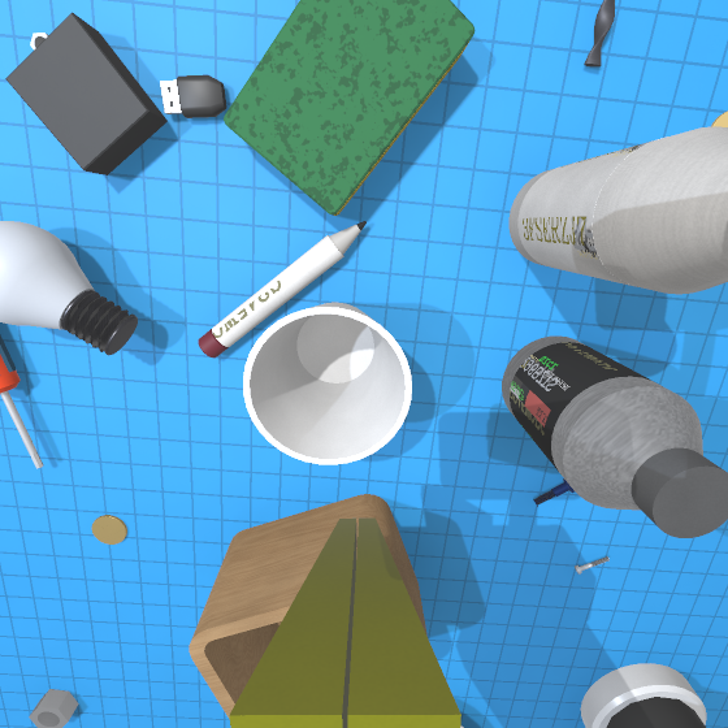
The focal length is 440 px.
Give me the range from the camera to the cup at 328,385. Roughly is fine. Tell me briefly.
I'd estimate 26 cm.
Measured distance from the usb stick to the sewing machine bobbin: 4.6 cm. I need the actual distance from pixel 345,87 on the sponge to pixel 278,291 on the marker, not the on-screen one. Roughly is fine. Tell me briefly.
Roughly 10 cm in a straight line.
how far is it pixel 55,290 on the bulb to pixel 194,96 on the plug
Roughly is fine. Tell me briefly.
Close to 12 cm.
